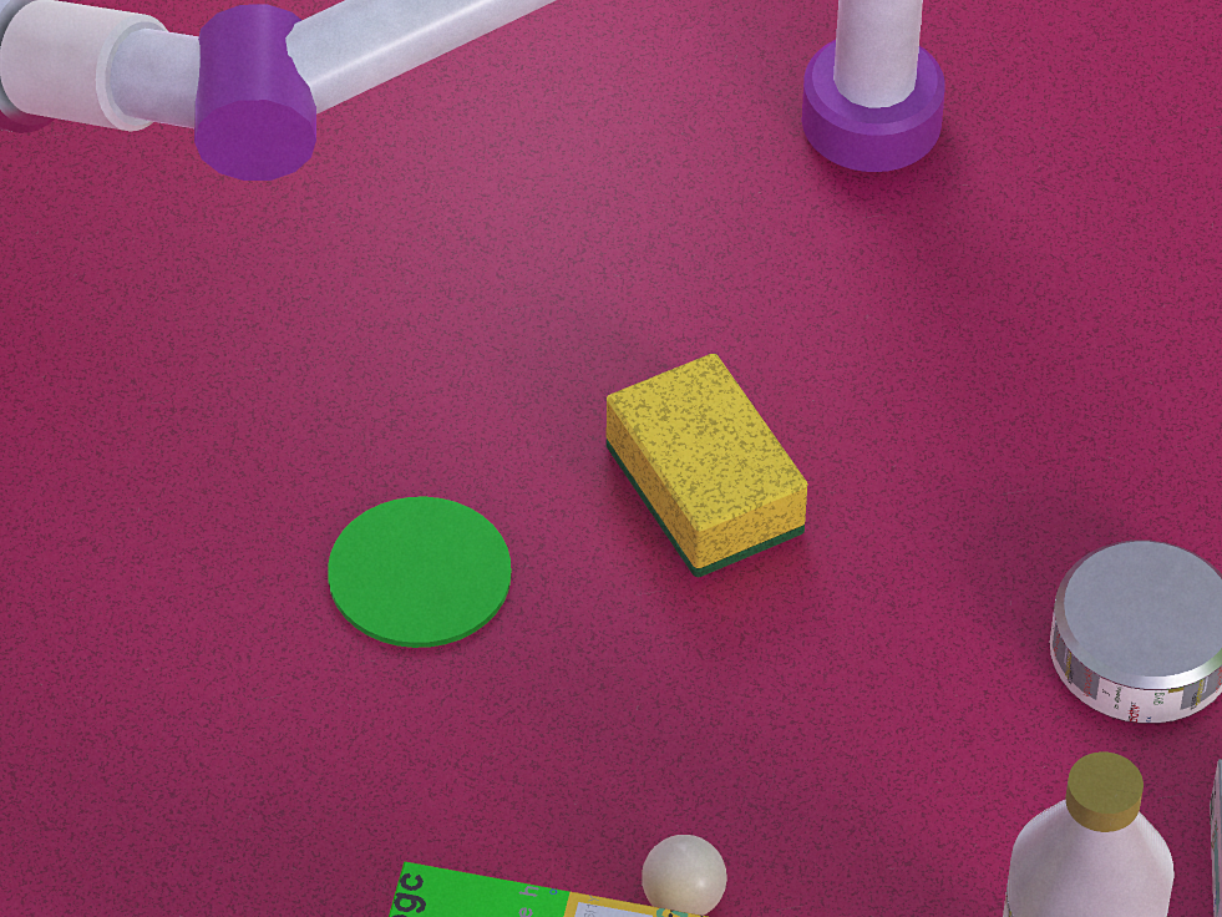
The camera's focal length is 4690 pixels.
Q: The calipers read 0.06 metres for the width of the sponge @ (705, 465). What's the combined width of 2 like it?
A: 0.12 metres
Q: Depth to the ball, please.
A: 1.81 metres
